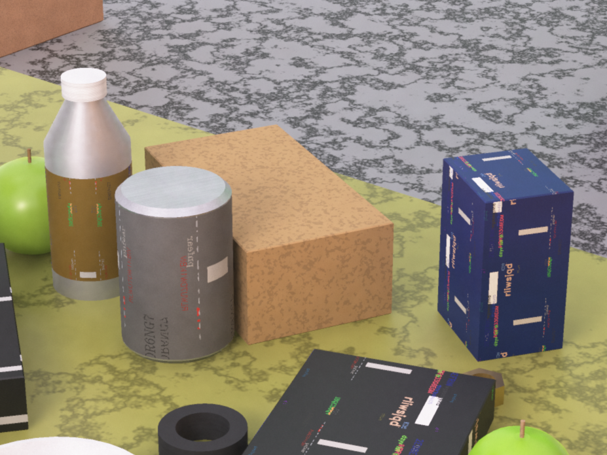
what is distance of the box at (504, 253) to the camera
1.098 m.
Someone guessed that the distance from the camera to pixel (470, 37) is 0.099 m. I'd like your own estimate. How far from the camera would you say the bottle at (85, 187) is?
1.166 m.
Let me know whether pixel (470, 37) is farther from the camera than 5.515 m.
Nope.
